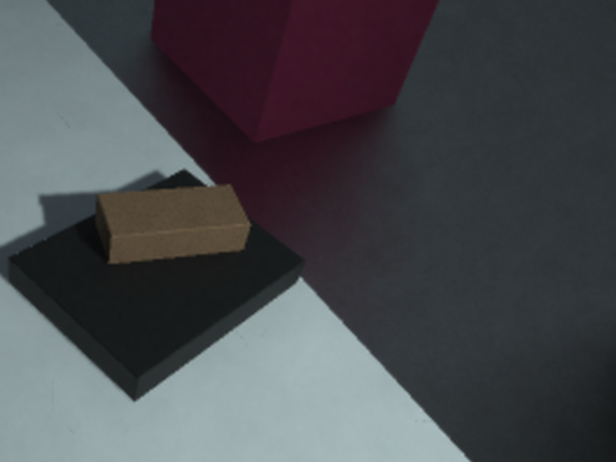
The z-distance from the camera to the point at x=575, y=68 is 268 centimeters.
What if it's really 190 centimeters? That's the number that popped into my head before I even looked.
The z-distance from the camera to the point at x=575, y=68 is 268 centimeters.
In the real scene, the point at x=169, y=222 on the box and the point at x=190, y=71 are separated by 166 centimeters, point to point.
